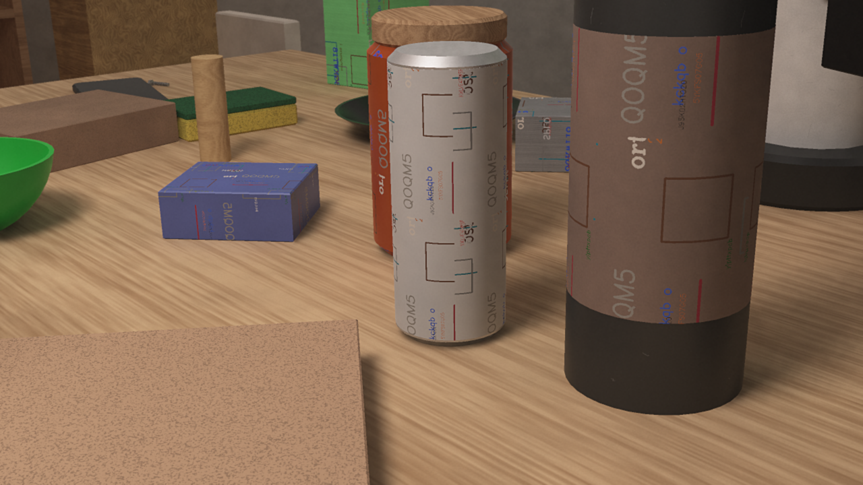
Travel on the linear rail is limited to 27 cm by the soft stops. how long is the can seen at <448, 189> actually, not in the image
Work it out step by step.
Distance ≈ 46.3 cm
Edge pixels: (447, 41), (447, 346)
Size in pixels = 346 − 41 = 305 px
Focal length ≈ 1030 px
True size = distance × size in pixels ÷ focal length = 46.3 × 305 ÷ 1030 = 13.7 cm
